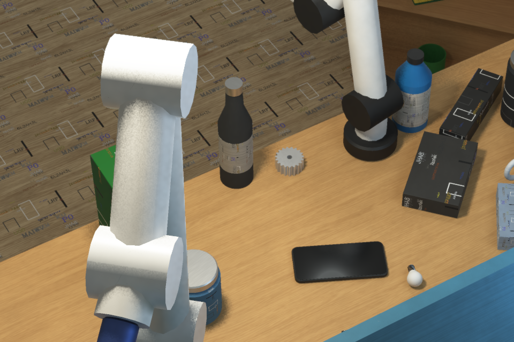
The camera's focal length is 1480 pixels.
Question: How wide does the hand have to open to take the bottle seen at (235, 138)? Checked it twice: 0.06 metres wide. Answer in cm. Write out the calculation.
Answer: Actual span = 6.0 cm (as stated)
No estimate is needed, so the answer is 6.0 cm.
